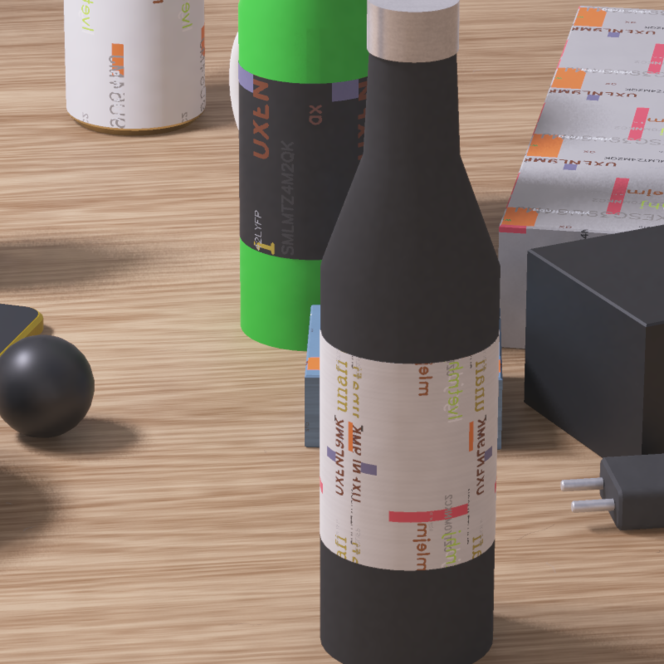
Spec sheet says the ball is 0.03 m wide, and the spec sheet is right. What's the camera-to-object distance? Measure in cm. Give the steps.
Physical span = 3.0 cm (your figure)
Edges: (7, 422), (79, 350)
Span in the image = sqrt((79 - 7)**2 + (422 - 350)**2) = 102 px
Focal length ~ 3900 px
Distance = focal length * physical span / span in the image = 3900 * 3.0 / 102 = 114.7 cm
